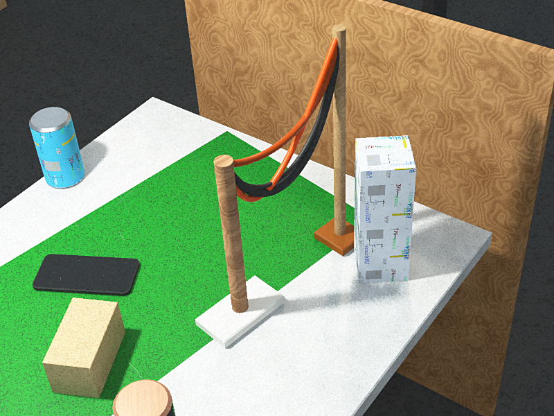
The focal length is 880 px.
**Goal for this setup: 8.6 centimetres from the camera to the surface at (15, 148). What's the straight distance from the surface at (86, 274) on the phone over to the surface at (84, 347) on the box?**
Approximately 19.3 centimetres

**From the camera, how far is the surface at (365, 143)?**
Approximately 116.5 centimetres

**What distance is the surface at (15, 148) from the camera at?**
Approximately 258.8 centimetres

